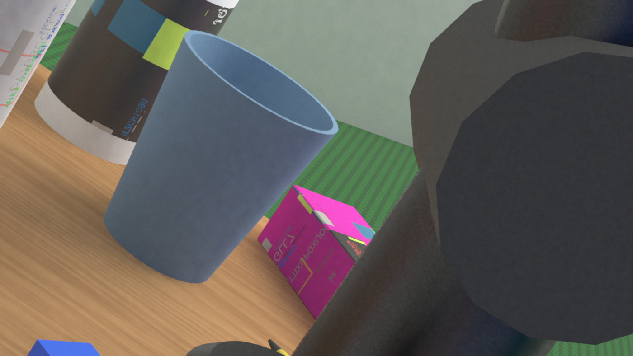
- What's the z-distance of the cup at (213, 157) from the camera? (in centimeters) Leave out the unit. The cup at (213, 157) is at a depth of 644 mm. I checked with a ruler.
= 64.4
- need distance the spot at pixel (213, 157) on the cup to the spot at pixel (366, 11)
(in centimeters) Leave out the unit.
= 327.1
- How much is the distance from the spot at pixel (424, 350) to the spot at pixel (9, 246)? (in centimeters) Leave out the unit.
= 28.3
